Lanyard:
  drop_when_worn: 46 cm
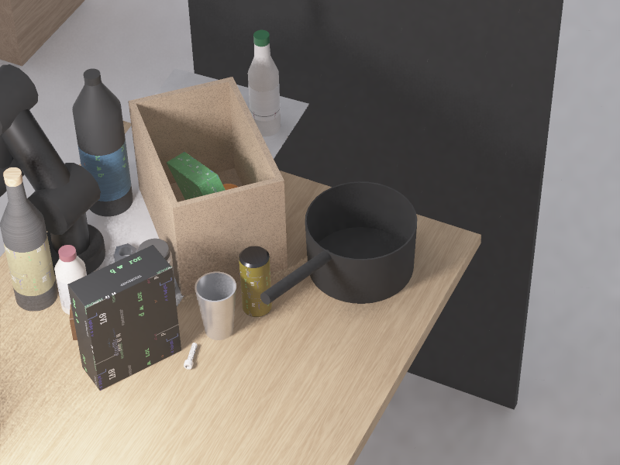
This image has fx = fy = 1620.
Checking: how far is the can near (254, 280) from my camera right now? ~281 cm.
